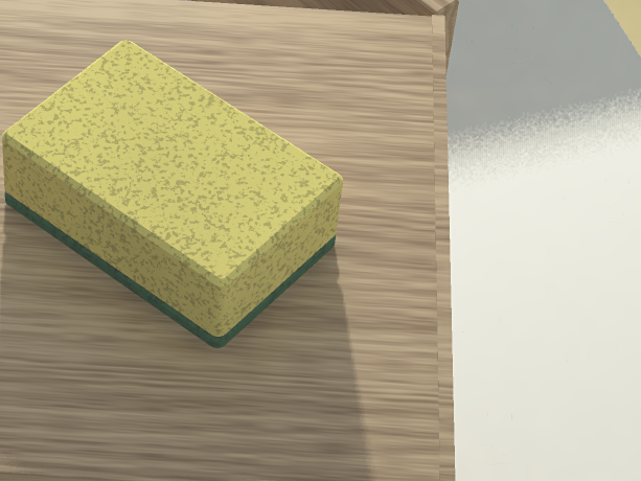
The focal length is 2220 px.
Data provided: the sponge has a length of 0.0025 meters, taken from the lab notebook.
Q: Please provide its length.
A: Roughly 0.119 meters. The 0.0025 meters figure must have the wrong number or unit.
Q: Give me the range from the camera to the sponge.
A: Around 0.825 meters
